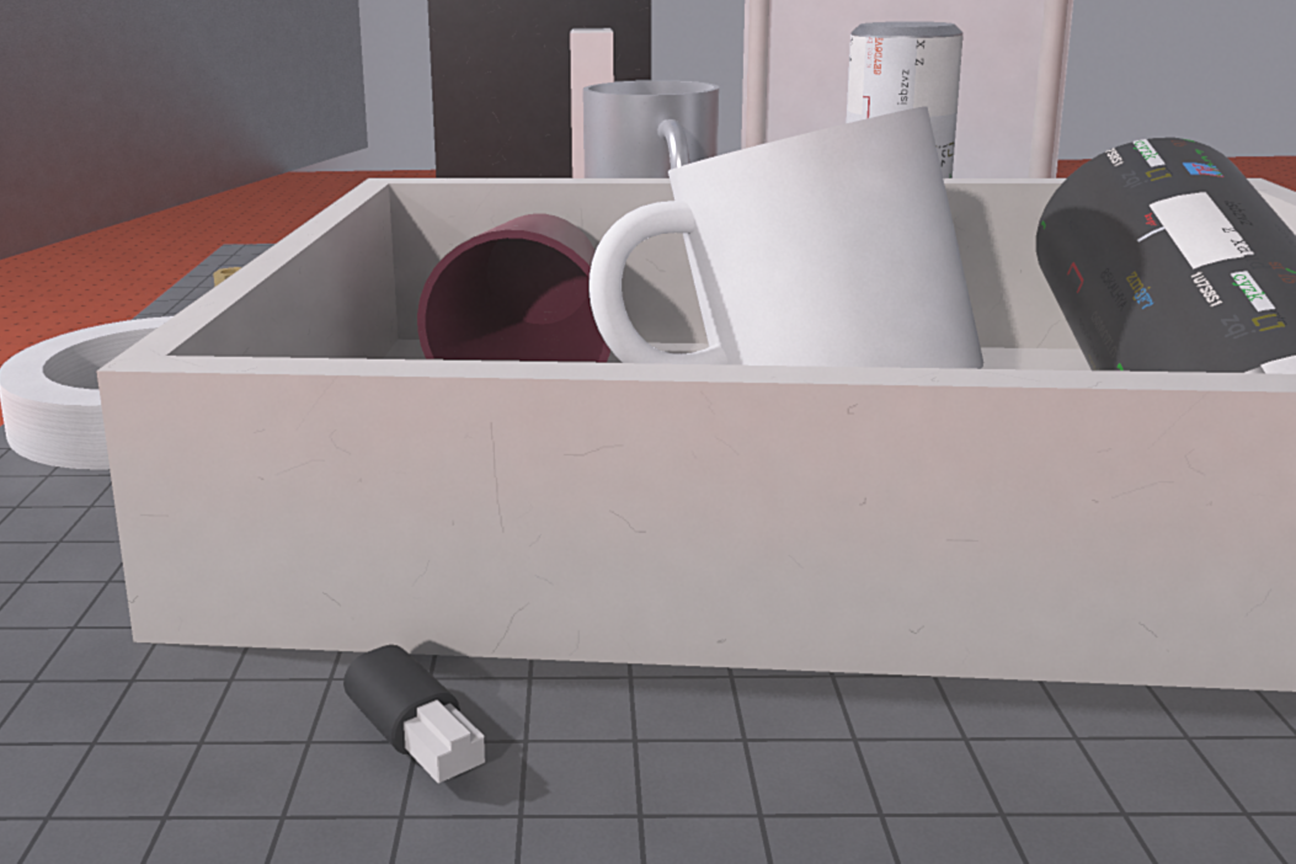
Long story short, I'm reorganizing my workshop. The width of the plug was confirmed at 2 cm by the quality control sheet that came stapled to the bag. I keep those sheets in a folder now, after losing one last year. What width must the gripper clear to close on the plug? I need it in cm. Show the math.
Physical size ≈ 2.0 cm (from the question)
There's nothing to calculate: the width is 2.0 cm.
